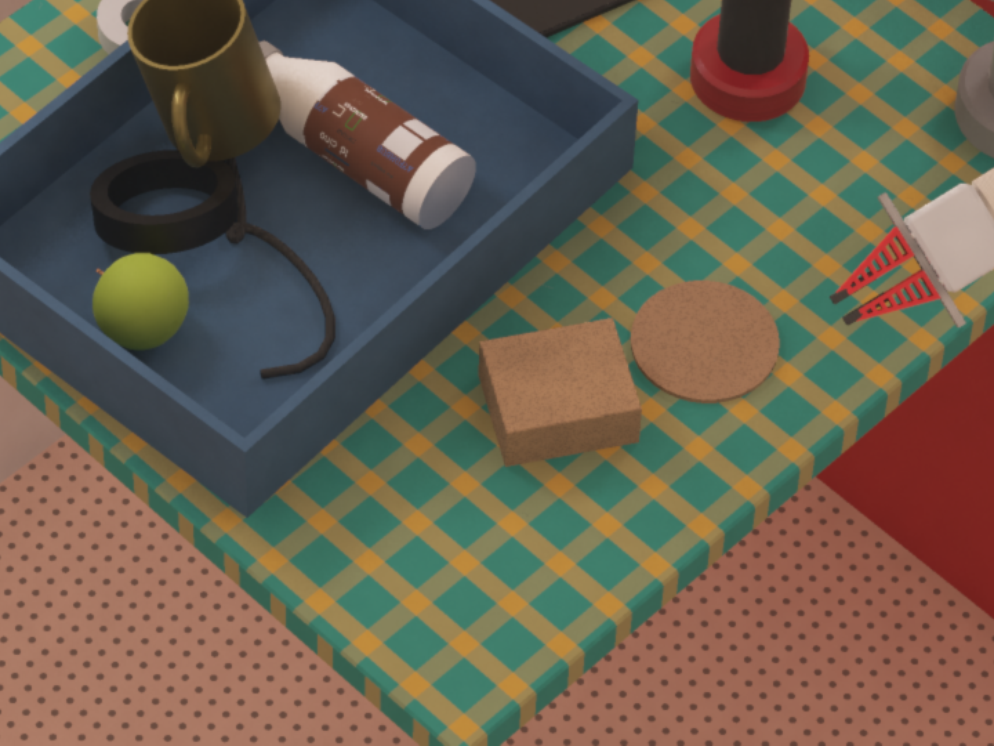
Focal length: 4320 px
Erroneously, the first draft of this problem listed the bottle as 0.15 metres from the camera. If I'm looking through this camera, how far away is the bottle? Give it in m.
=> Around 2.98 metres
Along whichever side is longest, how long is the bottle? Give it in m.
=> Around 0.17 metres
